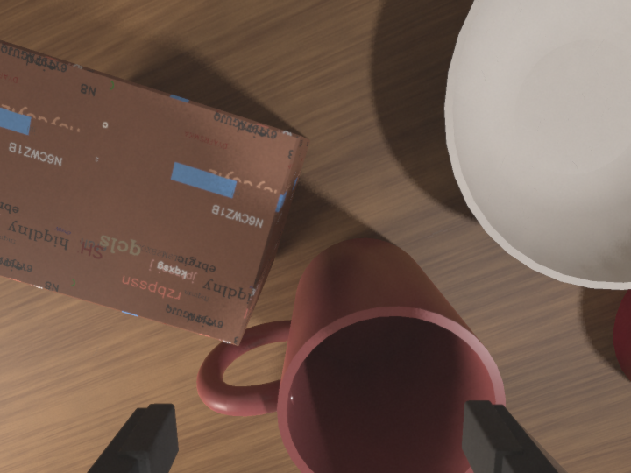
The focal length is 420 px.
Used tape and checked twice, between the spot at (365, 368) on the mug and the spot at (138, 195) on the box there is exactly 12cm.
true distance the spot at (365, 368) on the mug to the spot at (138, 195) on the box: 12cm
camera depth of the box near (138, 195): 9.2cm
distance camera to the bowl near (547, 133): 15.8cm
